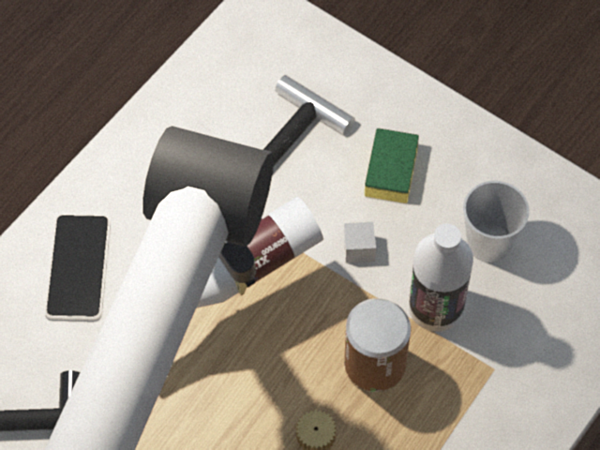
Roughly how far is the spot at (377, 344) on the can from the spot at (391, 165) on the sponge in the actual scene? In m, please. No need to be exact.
0.3 m.
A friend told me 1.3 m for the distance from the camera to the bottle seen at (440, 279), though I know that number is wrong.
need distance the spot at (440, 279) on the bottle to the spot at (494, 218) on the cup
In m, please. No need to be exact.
0.2 m.
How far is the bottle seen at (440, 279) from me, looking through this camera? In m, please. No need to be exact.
1.8 m.
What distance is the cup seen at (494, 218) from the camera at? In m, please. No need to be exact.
2 m.
